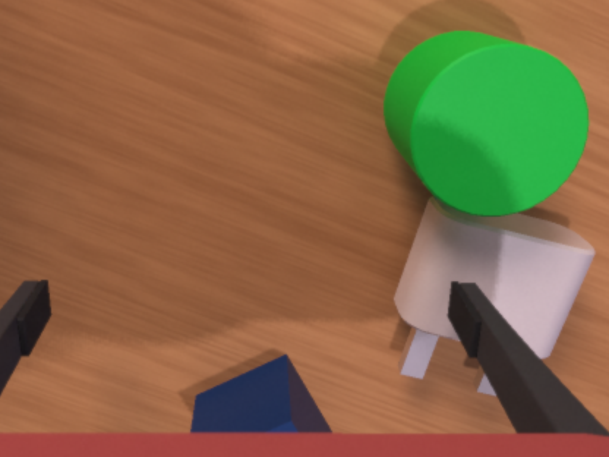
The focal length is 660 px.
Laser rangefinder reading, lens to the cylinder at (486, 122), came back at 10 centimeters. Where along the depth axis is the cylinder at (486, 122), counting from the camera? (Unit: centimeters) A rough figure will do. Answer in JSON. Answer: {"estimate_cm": 10}
